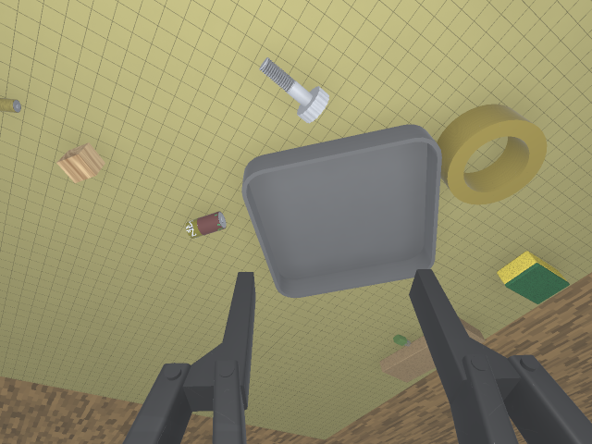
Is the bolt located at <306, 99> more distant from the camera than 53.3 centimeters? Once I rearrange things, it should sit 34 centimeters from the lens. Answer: No.
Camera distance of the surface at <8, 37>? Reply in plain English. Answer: The scene depth at the surface at <8, 37> is 35 centimeters.
